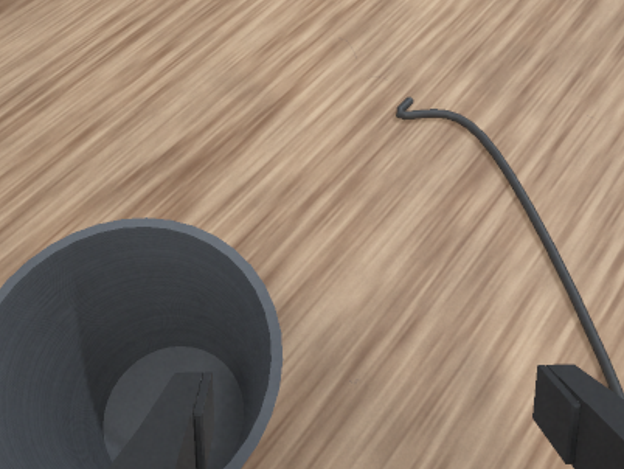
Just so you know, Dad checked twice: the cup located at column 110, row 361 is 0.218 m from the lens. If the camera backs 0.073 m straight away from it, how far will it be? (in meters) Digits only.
0.291
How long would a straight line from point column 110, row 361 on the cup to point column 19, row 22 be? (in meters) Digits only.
0.221
